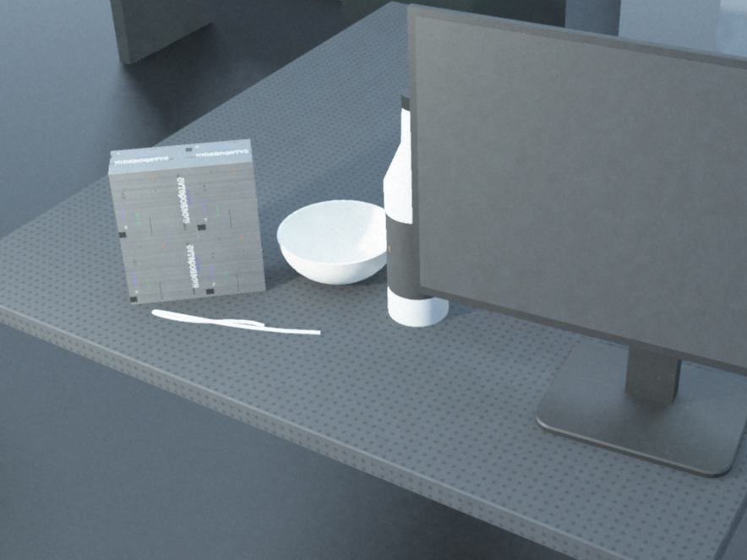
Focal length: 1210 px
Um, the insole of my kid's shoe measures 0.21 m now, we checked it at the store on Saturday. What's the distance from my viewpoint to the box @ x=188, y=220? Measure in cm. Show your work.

Real size ~ 17.0 cm
Edge pixels: (118, 228), (257, 214)
Size in pixels = sqrt((257 - 118)**2 + (228 - 214)**2) = 140 px
Distance from the camera = focal length * real size / size in pixels = 1210 * 17.0 / 140 = 146.9 cm
